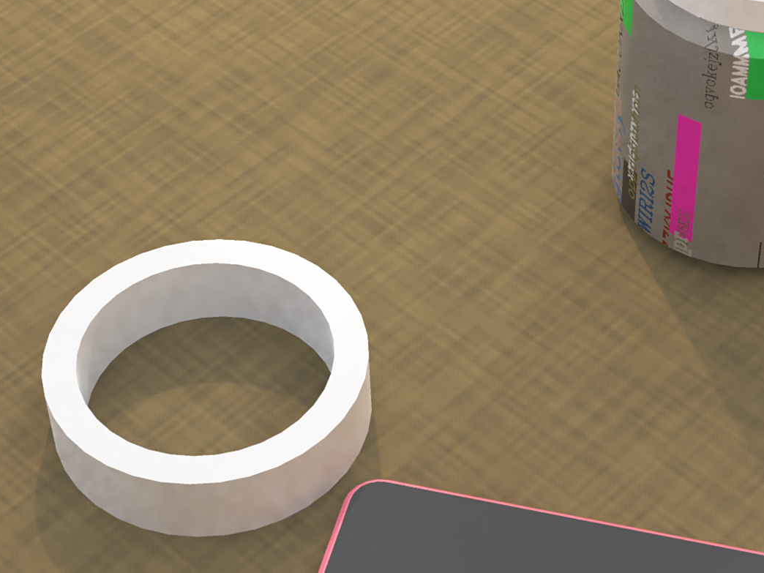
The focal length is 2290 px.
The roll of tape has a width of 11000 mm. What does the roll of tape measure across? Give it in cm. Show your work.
11000 mm can't be right, so I'll go by the picture.
Distance from the camera: about 66.2 cm
Edge pixels: (45, 397), (369, 378)
Size in the image = sqrt((369 - 45)^2 + (397 - 378)^2) = 325 px
Physical size = distance from the camera * size in the image / focal length = 66.2 * 325 / 2290 = 9.4 cm
